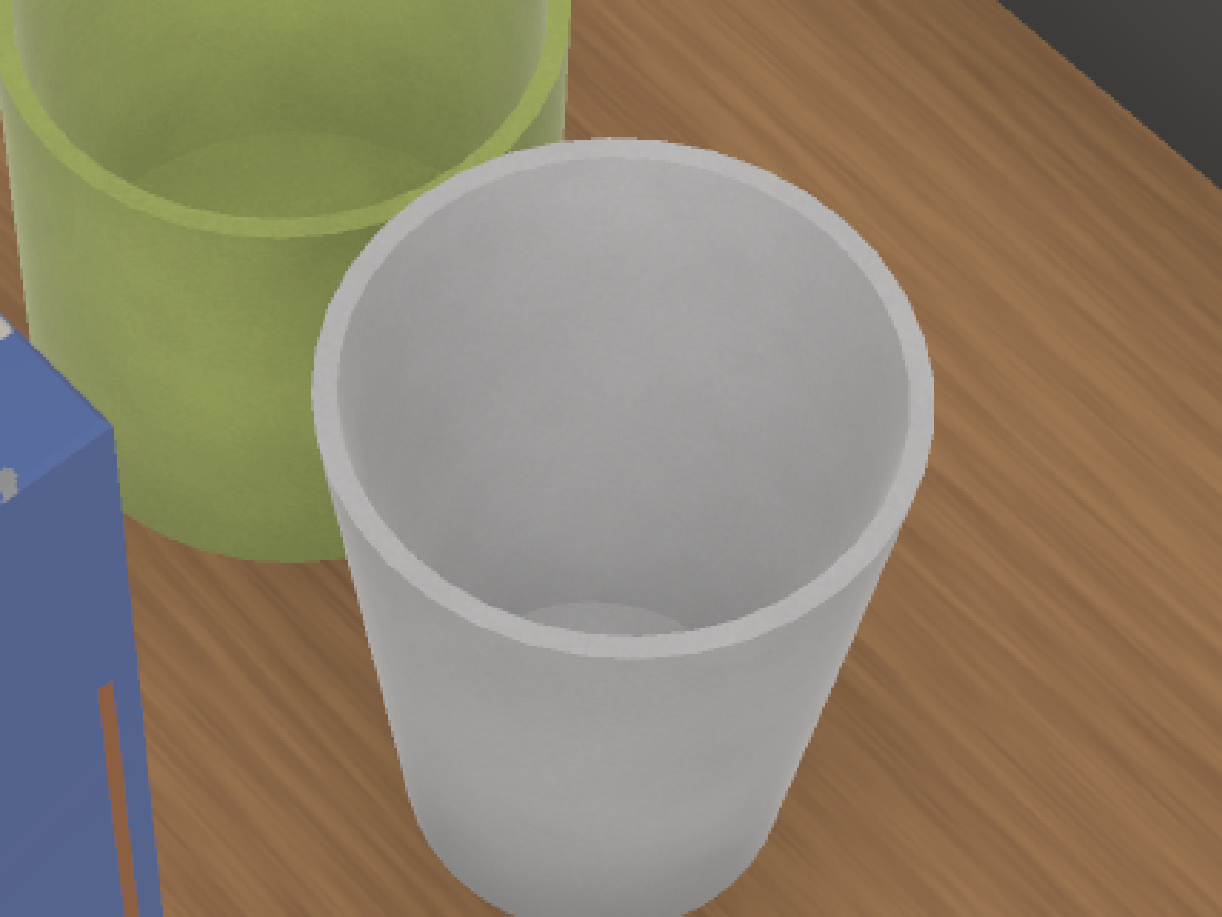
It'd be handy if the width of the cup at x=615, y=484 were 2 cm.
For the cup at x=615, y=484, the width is 7 cm.
